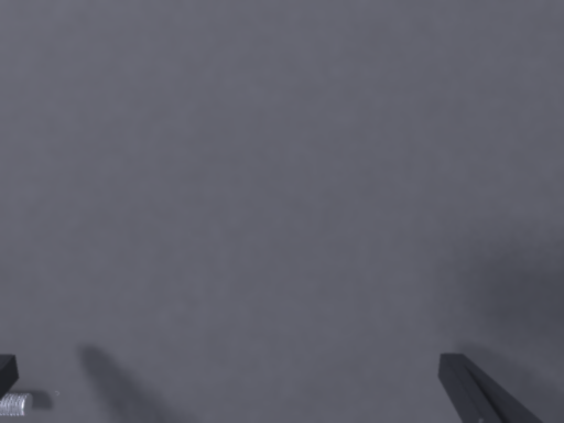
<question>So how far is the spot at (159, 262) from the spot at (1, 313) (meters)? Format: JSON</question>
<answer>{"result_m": 0.046}</answer>
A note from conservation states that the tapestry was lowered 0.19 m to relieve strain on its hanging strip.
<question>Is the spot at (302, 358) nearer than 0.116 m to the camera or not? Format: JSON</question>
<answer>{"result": false}</answer>
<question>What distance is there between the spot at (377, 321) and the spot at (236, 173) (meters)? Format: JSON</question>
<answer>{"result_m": 0.057}</answer>
